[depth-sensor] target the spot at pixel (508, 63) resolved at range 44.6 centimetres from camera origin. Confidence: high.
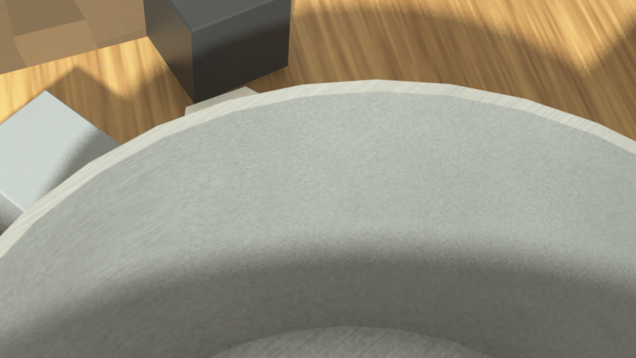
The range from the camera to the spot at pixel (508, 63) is 44.6 centimetres.
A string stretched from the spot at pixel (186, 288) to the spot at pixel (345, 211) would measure 5 centimetres.
